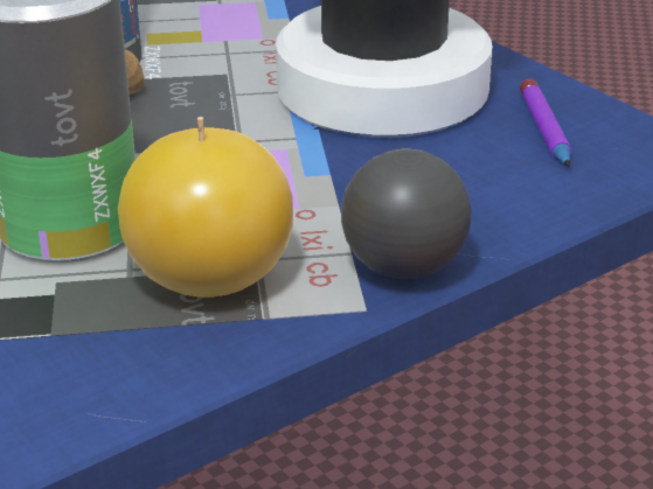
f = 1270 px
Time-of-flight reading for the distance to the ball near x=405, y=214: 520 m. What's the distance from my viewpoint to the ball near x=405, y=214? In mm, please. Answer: I think there's been a mix-up: it looks like 522 millimetres, not 520 m.
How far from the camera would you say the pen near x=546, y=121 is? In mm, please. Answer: About 667 millimetres
